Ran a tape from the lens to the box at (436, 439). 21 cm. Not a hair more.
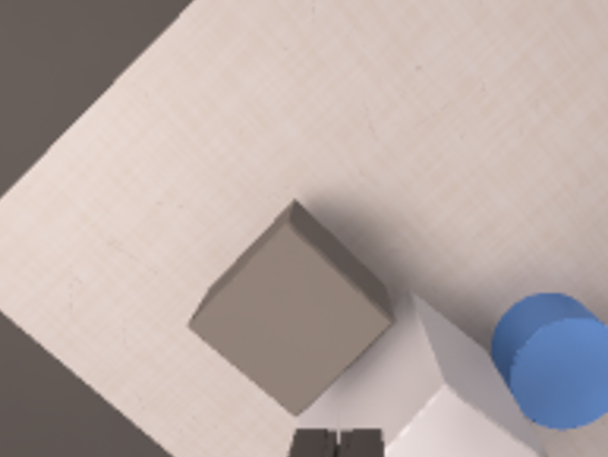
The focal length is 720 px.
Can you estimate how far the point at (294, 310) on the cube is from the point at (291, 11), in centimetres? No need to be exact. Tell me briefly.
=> Straight line: 12 cm.
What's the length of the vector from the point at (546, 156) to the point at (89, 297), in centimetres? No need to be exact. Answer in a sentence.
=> I get 20 cm.
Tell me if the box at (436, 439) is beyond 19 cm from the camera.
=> yes
